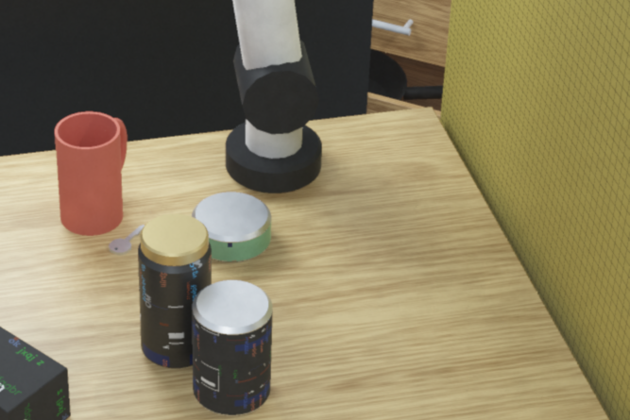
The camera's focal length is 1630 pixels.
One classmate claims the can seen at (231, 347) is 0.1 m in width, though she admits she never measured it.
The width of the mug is 0.07 m.
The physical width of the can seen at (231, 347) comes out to 0.07 m.
